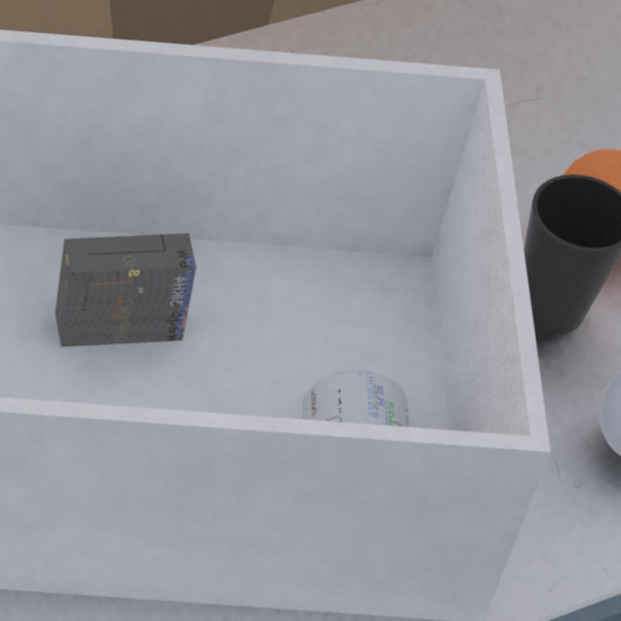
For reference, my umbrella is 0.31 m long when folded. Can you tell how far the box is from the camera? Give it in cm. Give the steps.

True size ~ 8.5 cm
Edge pixels: (57, 293), (192, 286)
Size in the image = sqrt((192 - 57)**2 + (293 - 286)**2) = 135 px
Focal length ~ 2380 px
Distance from the camera = focal length * true size / size in the image = 2380 * 8.5 / 135 = 149.9 cm
